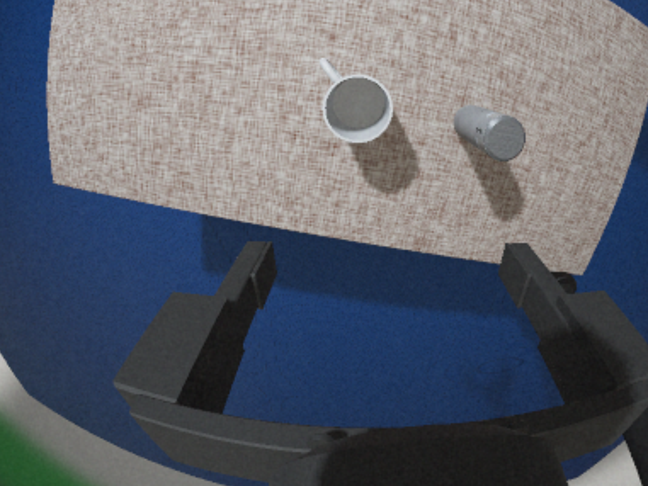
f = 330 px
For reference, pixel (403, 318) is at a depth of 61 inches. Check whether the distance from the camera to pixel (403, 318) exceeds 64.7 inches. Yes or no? no
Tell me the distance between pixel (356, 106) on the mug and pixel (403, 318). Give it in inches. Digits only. 51.6
